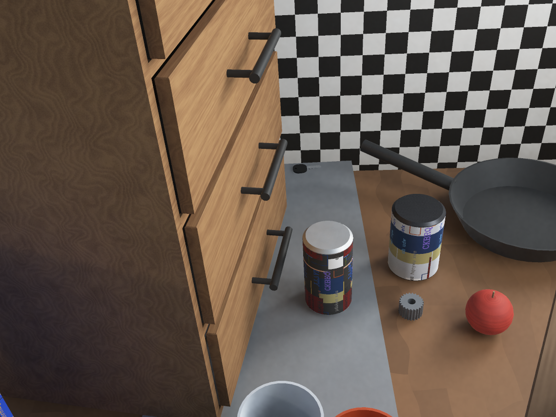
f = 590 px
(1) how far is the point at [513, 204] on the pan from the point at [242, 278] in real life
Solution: Roughly 20.5 inches
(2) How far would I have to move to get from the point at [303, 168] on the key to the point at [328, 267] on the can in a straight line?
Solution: Roughly 14.9 inches
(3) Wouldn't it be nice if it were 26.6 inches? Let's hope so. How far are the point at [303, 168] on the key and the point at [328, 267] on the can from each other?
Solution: Roughly 14.9 inches
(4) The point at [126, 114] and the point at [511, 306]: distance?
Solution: Roughly 21.9 inches
